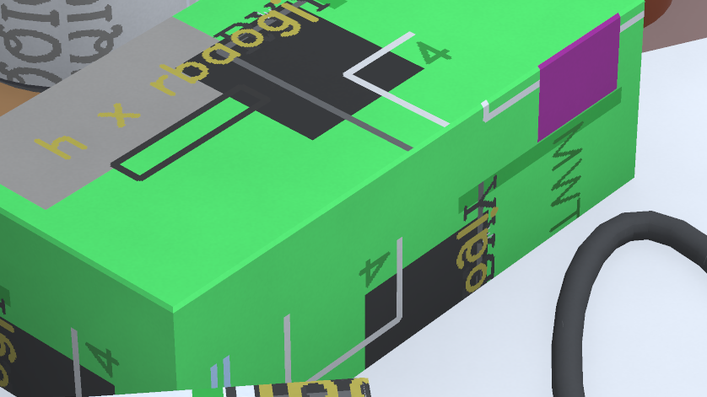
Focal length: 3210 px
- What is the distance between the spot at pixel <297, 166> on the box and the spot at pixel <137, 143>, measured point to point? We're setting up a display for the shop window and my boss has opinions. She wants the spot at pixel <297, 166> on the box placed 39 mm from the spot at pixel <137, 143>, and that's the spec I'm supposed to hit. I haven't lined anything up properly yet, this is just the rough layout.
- 36 mm
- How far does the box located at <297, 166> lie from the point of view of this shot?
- 687 mm from the camera.
